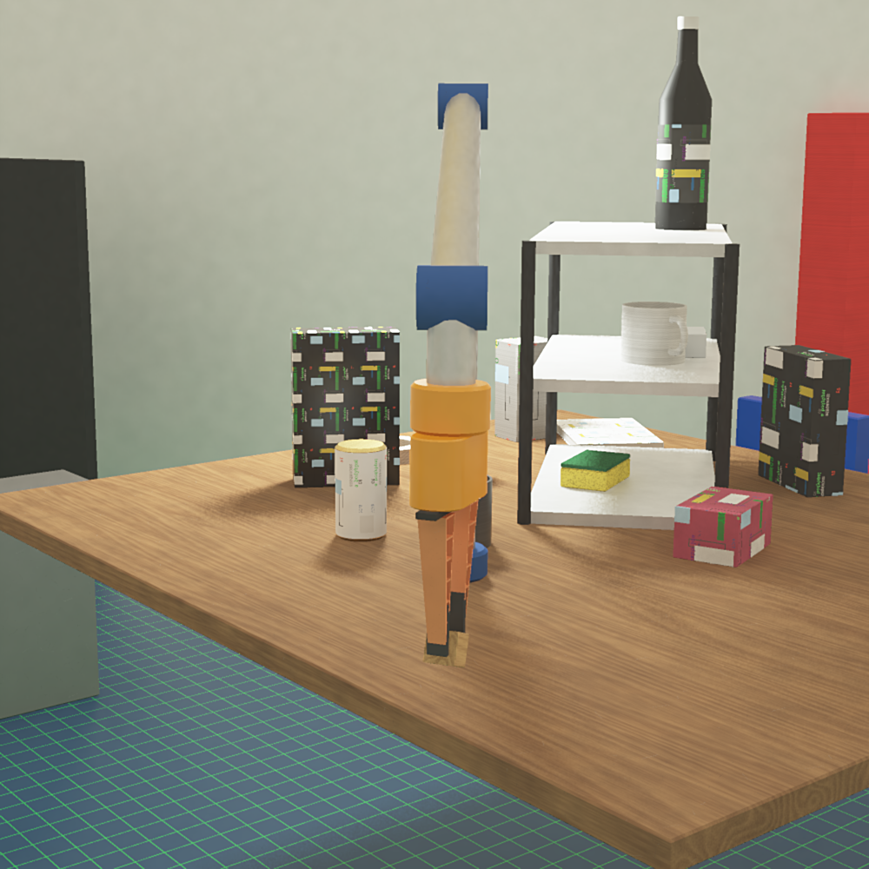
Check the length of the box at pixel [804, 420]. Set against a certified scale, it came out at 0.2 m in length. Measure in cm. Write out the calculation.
True span: about 20.0 cm (as stated)
There's nothing to calculate: the length is 20.0 cm.
